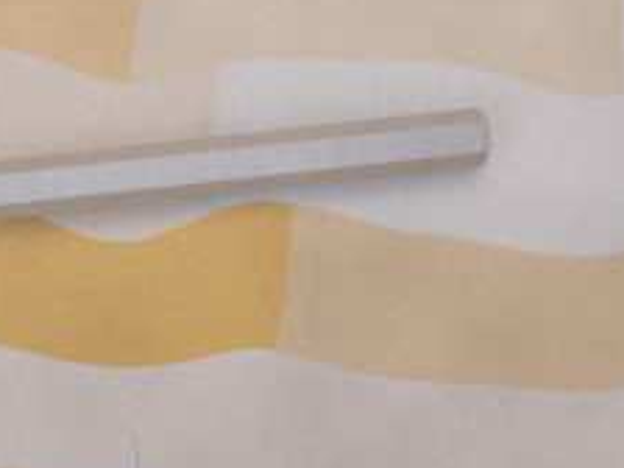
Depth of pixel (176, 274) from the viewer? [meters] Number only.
0.169
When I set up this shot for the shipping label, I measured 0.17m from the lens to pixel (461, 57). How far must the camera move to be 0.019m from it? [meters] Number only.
0.151
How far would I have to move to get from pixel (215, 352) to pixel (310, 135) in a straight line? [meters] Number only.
0.034
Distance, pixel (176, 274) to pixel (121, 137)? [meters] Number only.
0.021
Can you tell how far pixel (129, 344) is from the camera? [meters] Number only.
0.167
